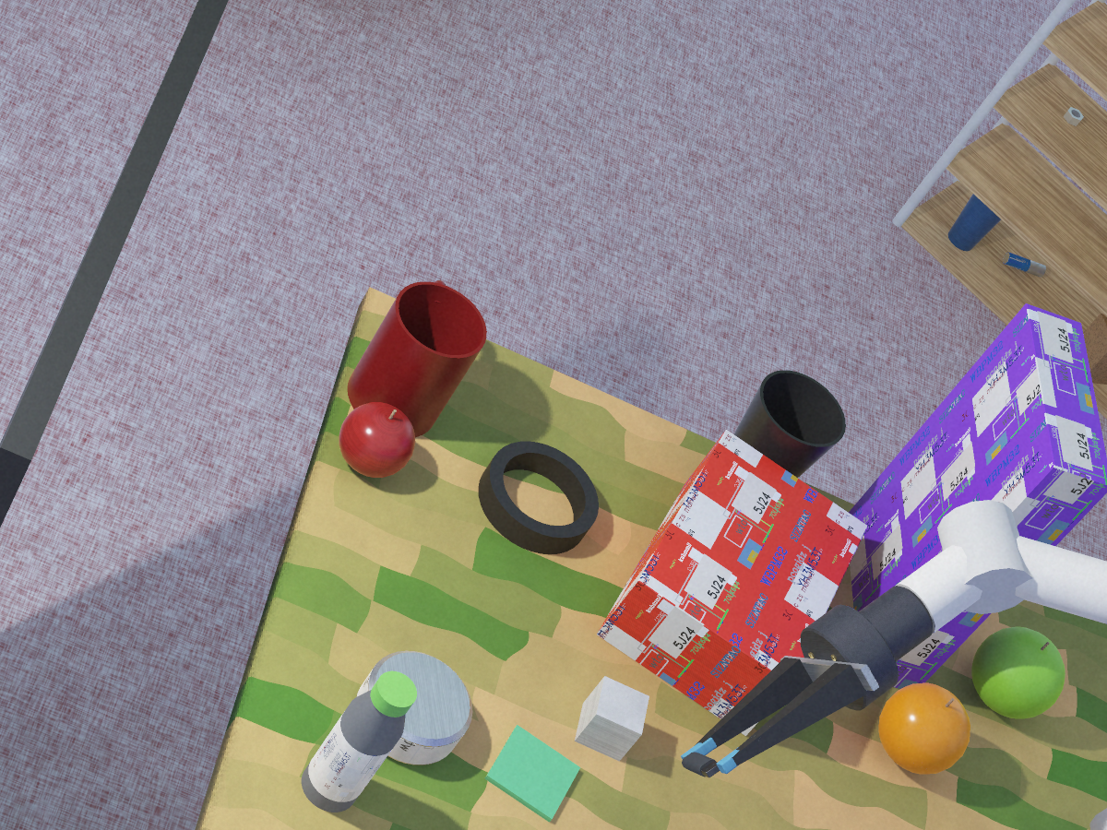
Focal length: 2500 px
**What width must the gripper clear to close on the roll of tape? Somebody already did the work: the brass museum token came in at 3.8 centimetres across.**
10 centimetres wide.

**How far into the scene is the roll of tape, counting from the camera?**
Estimated at 206 centimetres.

